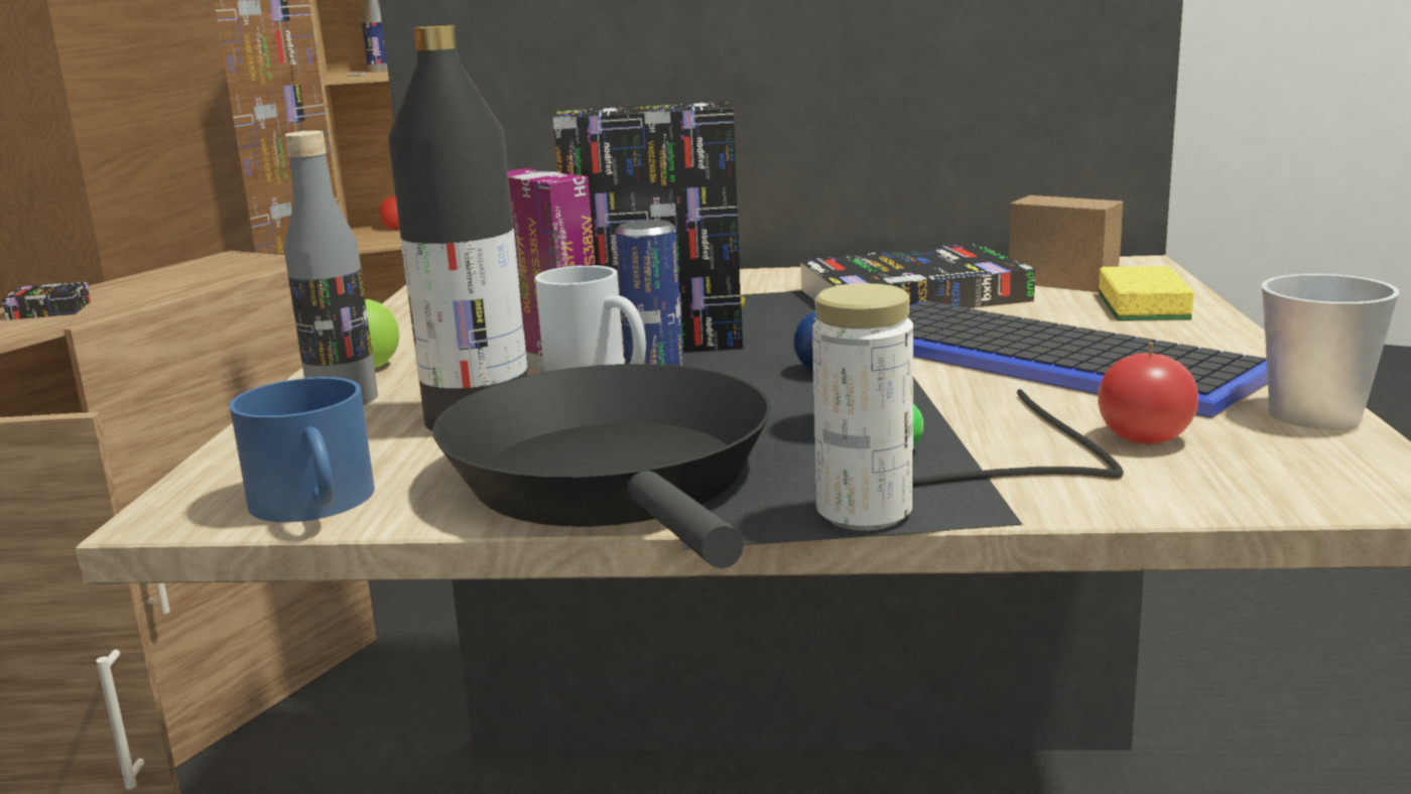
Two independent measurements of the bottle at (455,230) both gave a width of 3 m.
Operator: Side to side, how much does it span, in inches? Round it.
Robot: Roughly 3 in. The 3 m figure must have the wrong number or unit.
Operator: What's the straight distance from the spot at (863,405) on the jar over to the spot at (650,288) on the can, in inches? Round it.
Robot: Straight line: 15 in.
